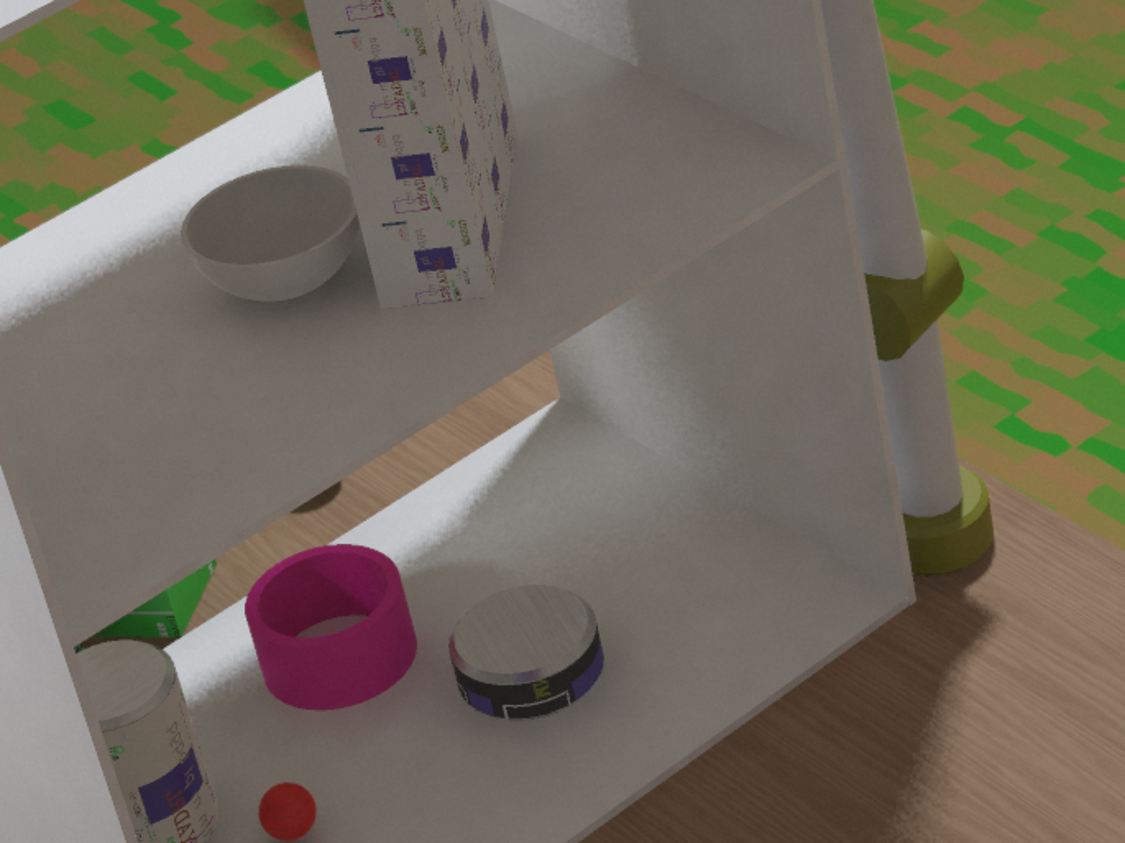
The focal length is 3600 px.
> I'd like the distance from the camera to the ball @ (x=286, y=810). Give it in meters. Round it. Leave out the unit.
2
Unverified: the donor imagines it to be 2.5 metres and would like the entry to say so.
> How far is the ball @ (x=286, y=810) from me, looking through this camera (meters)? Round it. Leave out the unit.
2
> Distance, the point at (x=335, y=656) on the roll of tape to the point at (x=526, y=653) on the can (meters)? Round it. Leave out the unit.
0.1
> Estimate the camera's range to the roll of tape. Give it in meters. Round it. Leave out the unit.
2
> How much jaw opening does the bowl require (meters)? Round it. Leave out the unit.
0.1
